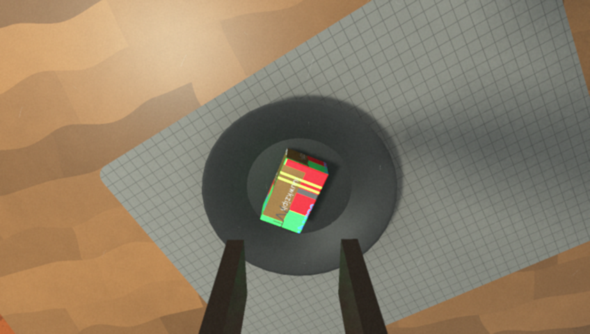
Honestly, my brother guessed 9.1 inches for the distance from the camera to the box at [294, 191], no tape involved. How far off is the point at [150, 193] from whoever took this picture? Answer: roughly 13 inches
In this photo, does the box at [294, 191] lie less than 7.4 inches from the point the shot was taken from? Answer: no
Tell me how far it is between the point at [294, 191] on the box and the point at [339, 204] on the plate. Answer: roughly 2.2 inches
